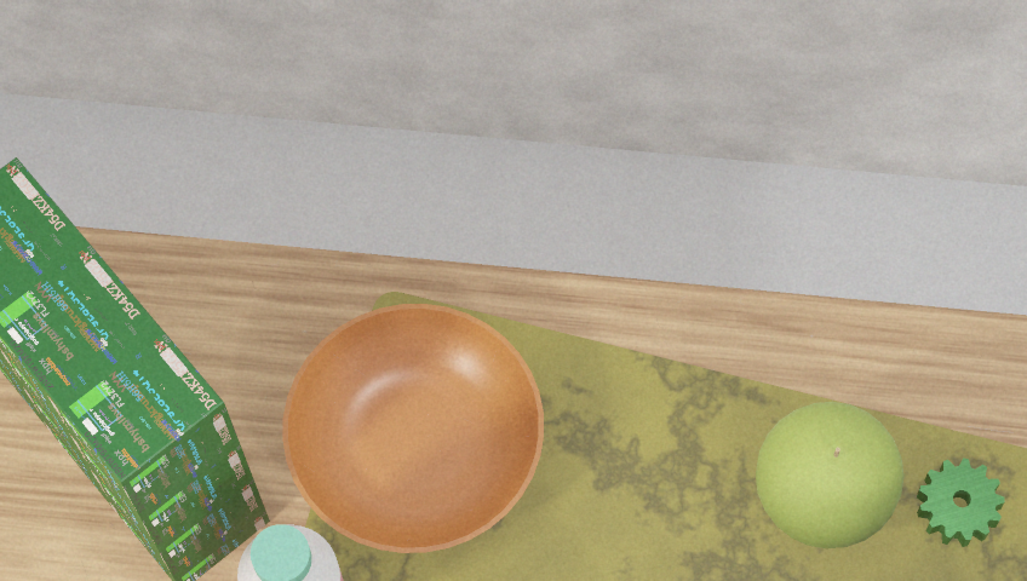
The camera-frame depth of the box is 1.27 meters.
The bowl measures 0.14 meters across.
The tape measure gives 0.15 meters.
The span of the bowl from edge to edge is 0.15 meters.
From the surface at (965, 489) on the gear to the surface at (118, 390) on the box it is 0.5 meters.
